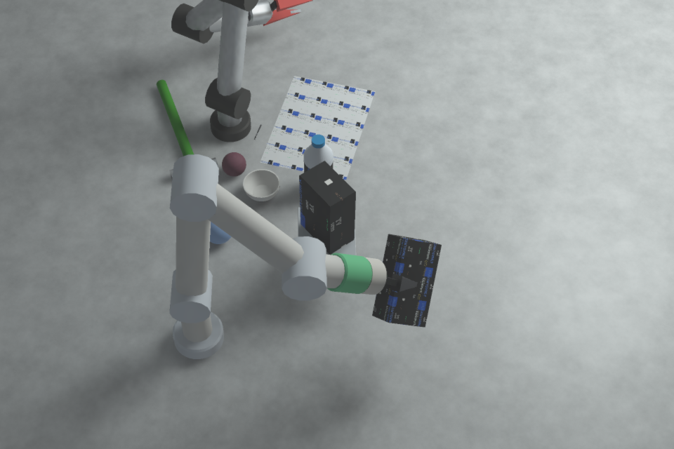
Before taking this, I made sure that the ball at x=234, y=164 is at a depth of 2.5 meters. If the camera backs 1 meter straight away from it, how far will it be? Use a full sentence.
It works out to 3.5 meters.
